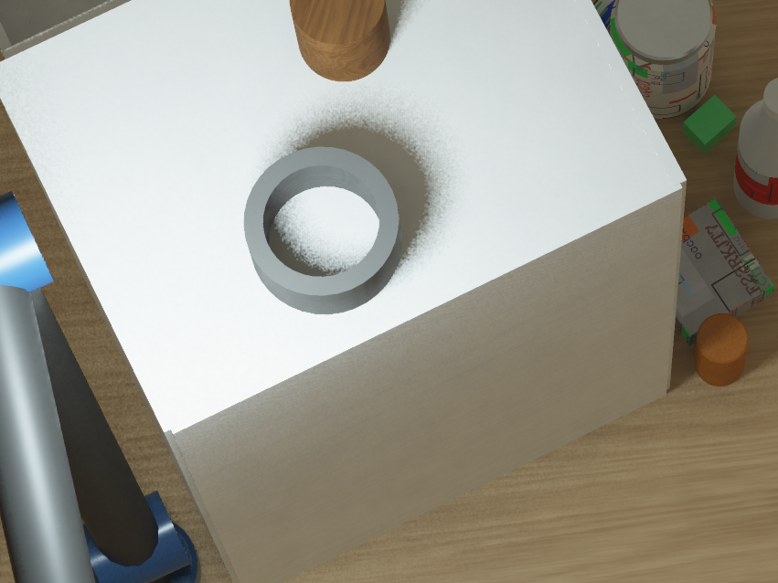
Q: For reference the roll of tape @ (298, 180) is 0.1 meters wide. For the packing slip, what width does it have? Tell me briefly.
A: 0.1 meters, going by the figure you gave.
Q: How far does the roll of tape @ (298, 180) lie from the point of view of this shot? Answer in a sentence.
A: It's 2.56 meters away.
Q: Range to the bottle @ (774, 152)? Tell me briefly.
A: 3.03 meters.
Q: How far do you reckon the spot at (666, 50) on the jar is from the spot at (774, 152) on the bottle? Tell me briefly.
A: 0.12 meters
